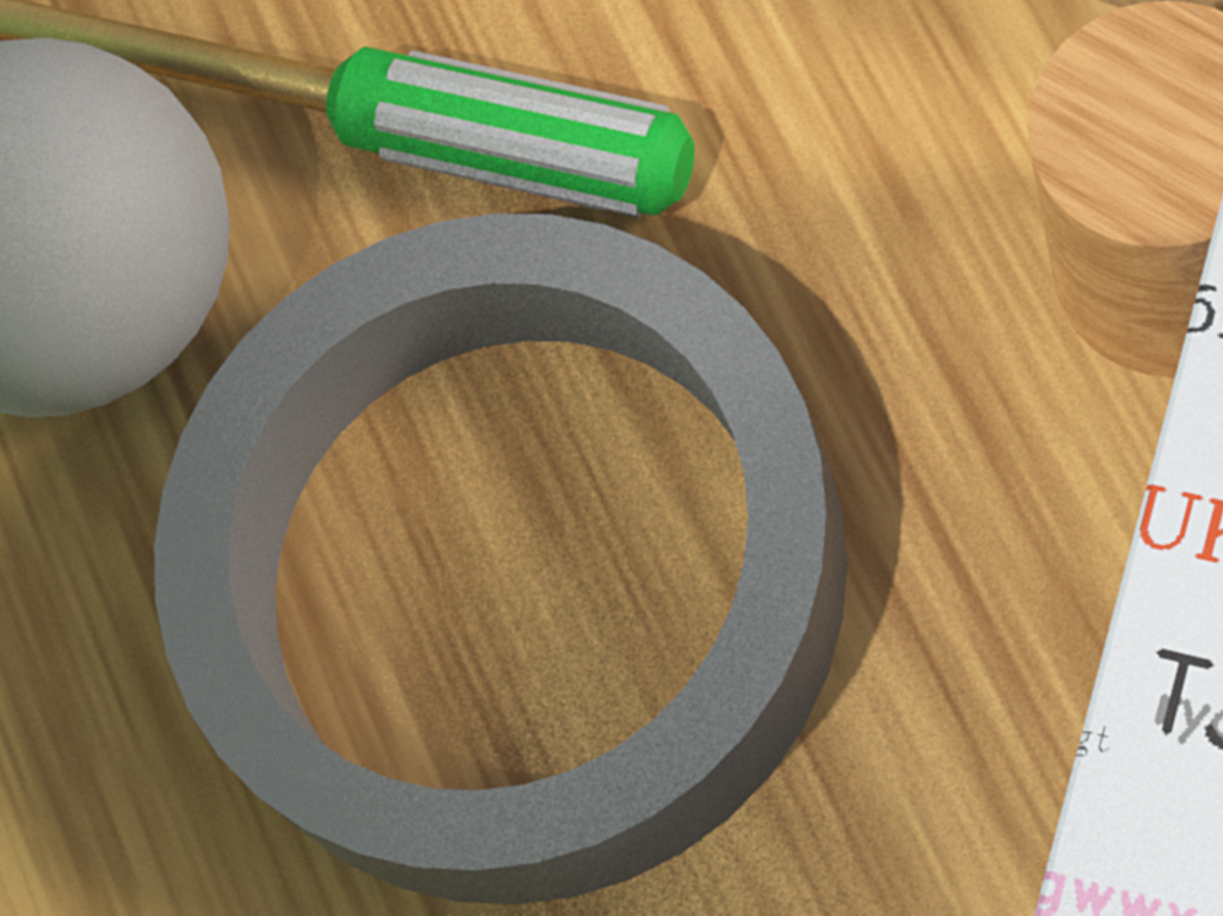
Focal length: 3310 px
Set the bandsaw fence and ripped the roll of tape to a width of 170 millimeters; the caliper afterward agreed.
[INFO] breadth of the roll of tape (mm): 170
